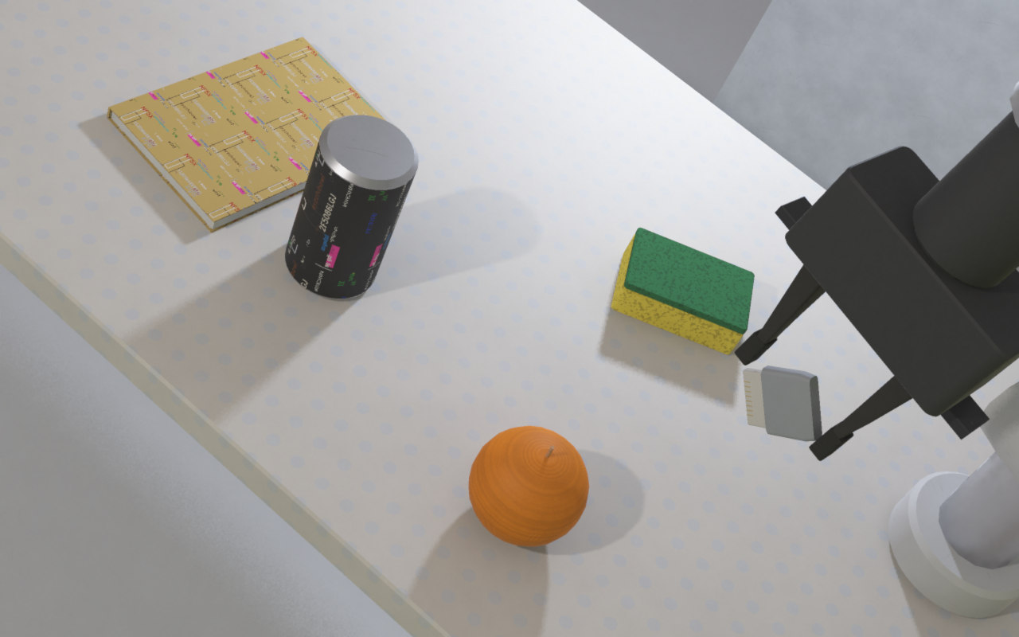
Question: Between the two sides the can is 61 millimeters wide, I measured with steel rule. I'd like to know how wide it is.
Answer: 61 millimeters.

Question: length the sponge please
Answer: 99 millimeters.

